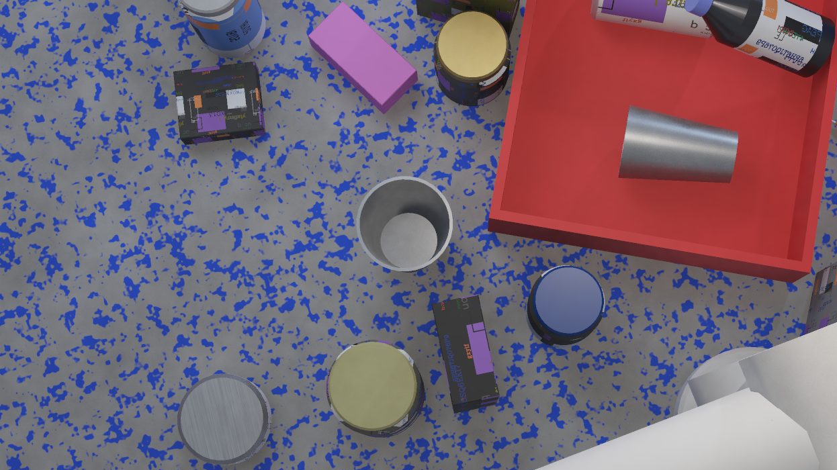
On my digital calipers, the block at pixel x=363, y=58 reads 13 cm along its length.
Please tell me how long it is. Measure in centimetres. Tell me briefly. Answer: Using the given value, 13 cm.
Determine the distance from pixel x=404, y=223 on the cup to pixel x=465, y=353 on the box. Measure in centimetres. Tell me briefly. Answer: Straight line: 28 cm.
